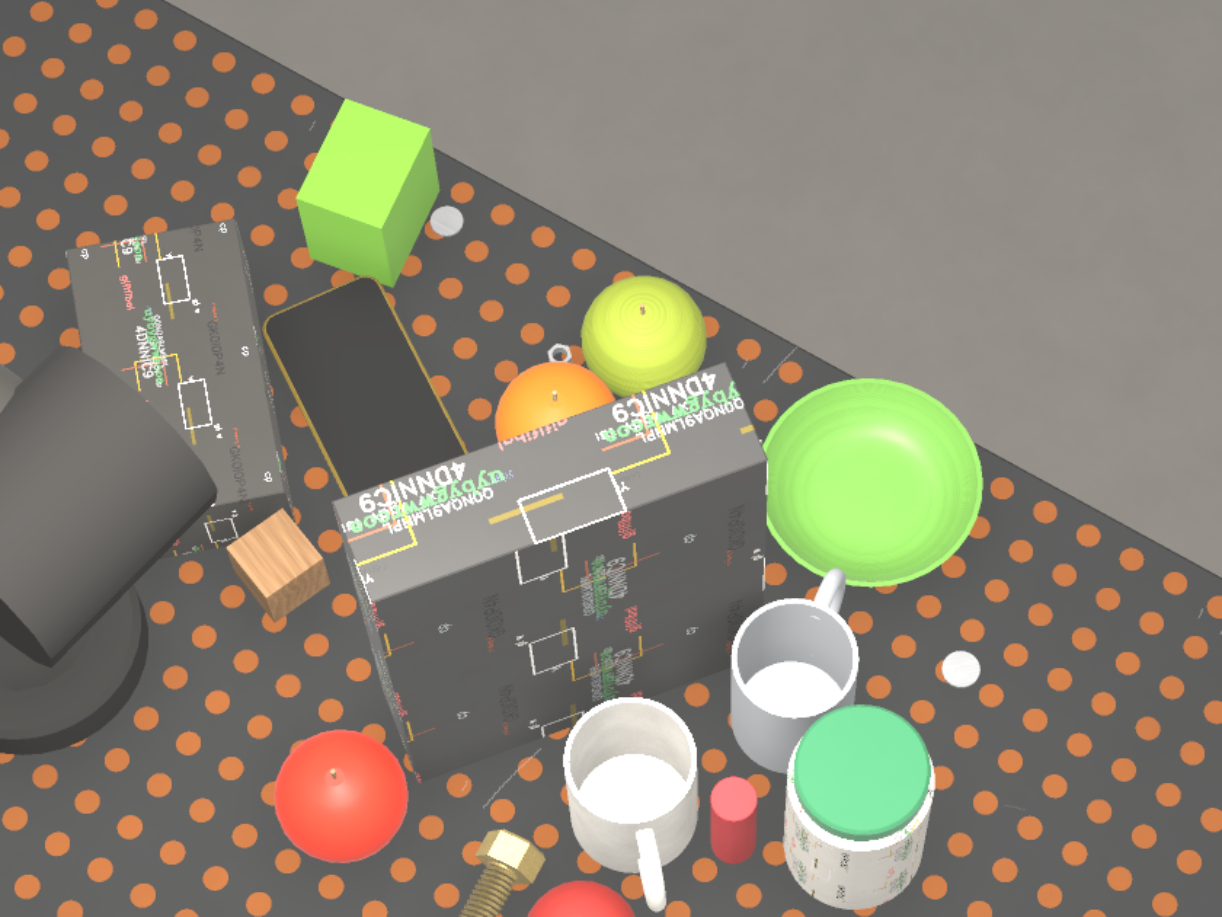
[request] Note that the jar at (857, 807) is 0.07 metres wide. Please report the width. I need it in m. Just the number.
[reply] 0.07
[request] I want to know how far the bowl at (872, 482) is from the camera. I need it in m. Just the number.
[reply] 1.82
